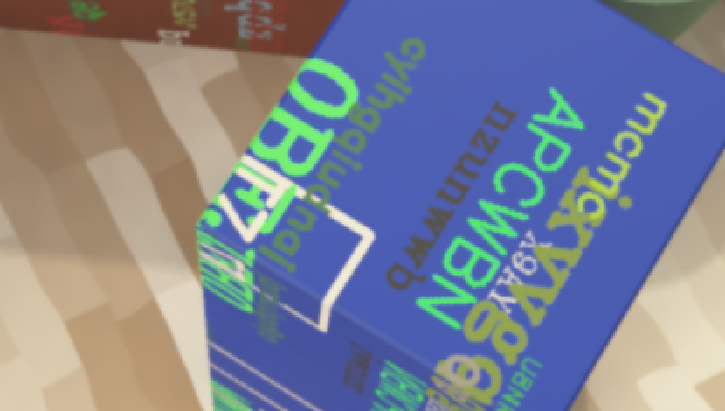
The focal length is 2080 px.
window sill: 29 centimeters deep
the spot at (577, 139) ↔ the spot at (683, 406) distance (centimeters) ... 20.4
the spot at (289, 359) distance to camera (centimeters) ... 39.9
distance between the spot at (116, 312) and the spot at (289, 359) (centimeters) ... 15
